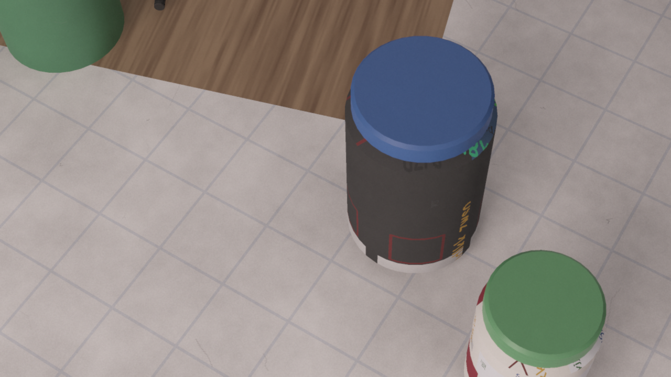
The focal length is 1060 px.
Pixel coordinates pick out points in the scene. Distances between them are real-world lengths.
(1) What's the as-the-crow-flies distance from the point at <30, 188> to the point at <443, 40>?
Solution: approx 30.3 centimeters
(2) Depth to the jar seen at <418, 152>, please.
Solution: Close to 55.7 centimeters.
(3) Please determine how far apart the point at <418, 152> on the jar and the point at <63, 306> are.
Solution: They're about 25.8 centimeters apart.
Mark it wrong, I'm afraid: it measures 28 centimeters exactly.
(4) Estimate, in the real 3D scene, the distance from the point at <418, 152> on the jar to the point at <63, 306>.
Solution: 28 centimeters
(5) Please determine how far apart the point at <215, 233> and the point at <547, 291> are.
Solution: Straight line: 25.8 centimeters.
